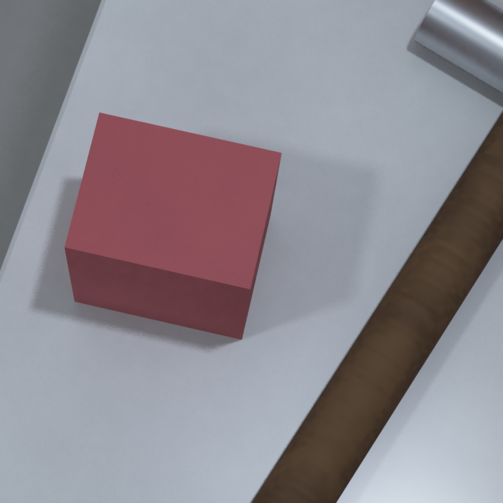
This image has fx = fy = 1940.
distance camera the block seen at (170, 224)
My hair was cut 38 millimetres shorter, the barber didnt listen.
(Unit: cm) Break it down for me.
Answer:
Actual span ≈ 6.4 cm
Opposite edges: (75, 203), (263, 246)
Span in the image = √((263 − 75)² + (246 − 203)²) = 193 px
Depth = focal length × actual span / span in the image = 1940 × 6.4 / 193 = 64.3 cm
